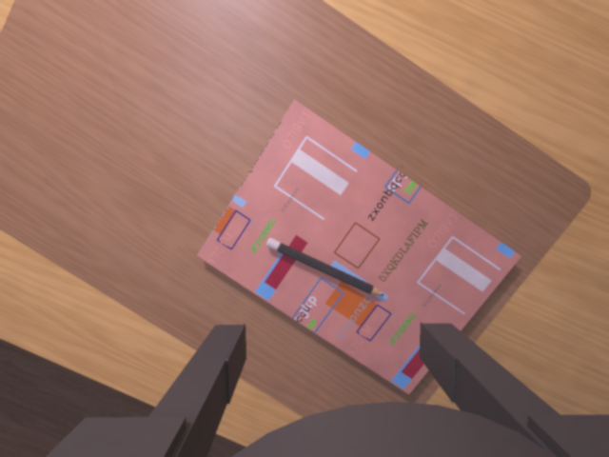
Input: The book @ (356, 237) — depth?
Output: 0.212 m
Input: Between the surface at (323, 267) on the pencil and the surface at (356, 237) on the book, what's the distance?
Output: 0.034 m
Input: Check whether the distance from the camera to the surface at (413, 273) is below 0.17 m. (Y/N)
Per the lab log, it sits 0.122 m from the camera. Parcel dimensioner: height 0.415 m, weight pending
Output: Y
